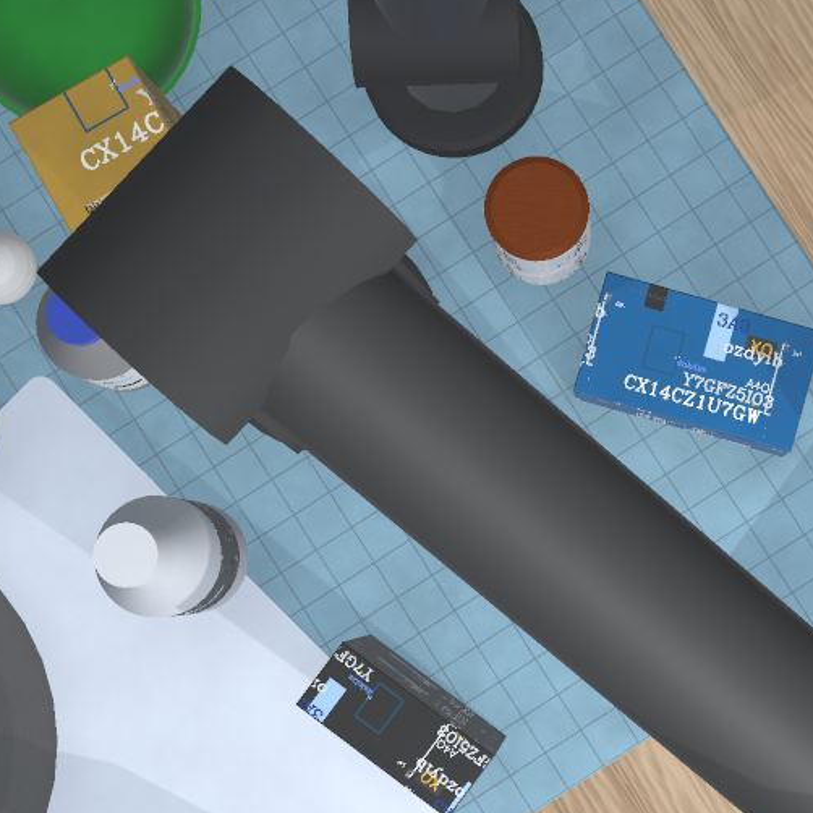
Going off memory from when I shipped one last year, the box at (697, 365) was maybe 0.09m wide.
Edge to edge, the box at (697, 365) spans 0.07m.
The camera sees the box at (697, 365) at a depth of 1.58m.
